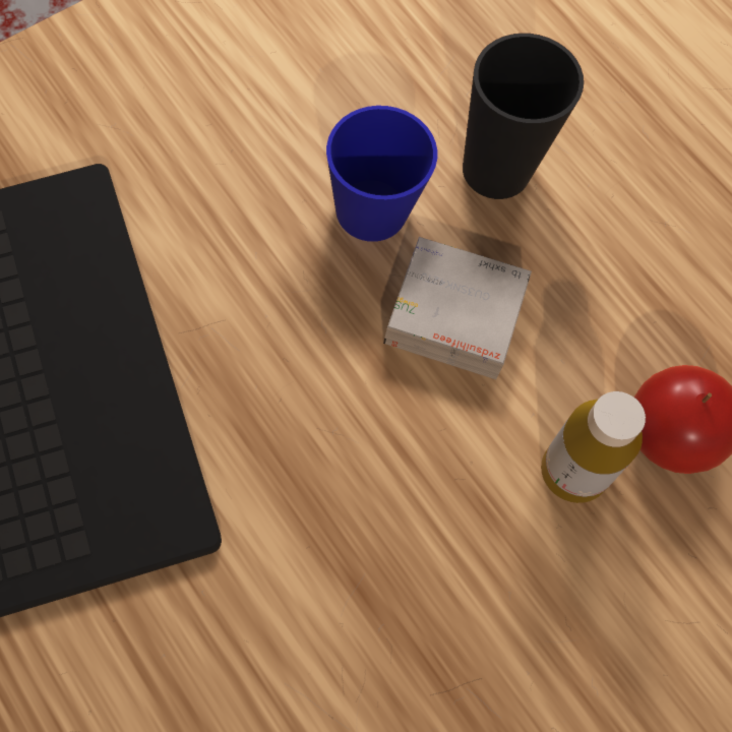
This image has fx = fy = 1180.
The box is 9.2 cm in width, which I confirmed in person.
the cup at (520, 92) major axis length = 13.7 cm.
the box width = 9.2 cm.
